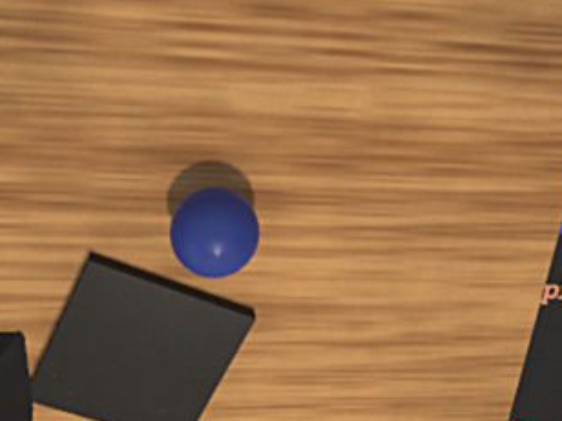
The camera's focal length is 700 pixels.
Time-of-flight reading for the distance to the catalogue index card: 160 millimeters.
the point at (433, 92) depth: 303 millimeters
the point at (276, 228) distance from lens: 323 millimeters
